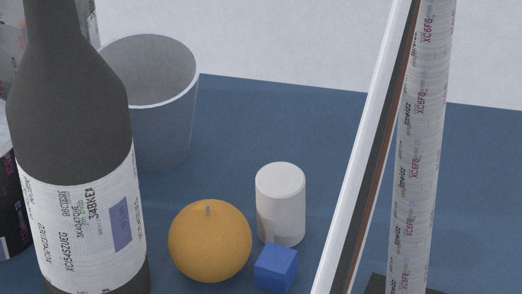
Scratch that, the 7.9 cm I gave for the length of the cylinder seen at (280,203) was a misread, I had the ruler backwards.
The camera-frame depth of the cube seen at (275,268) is 93.7 cm.
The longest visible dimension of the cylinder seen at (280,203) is 6.3 cm.
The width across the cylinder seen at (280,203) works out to 3.5 cm.
